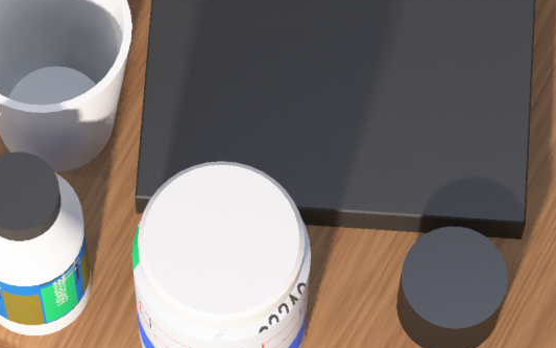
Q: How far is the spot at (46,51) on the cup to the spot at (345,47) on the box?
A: 0.4 feet
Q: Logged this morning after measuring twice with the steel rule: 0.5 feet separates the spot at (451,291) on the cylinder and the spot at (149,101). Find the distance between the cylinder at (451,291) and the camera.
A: 4.4 feet
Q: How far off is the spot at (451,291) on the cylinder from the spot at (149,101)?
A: 0.5 feet
